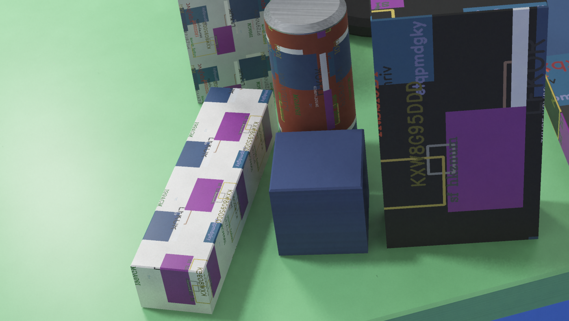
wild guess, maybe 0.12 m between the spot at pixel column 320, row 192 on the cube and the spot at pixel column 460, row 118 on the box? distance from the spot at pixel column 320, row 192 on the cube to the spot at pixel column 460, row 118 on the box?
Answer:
Looks like 0.099 m.
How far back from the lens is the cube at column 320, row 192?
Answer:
I'd say 0.719 m.
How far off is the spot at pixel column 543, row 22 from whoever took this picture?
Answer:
That's 0.638 m.
